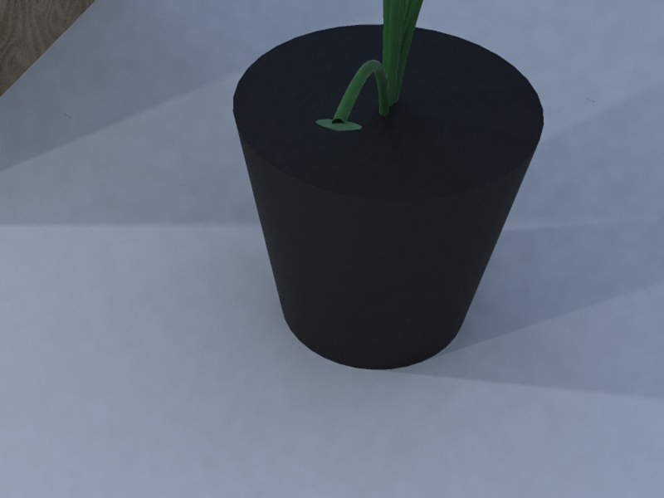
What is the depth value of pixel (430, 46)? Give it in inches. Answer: Depth: 17.5 in.
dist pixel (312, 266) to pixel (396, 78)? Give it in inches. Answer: About 3.2 in, straight-line.
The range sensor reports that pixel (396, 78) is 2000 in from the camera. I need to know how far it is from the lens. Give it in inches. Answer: 2000 in can't be right. It looks like about 15.9 in.
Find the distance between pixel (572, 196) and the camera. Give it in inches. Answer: Depth: 21.6 in.
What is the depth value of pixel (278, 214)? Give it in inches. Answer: Pixel (278, 214) sits about 15.8 in away.
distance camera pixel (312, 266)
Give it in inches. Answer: 16.2 in, roughly.
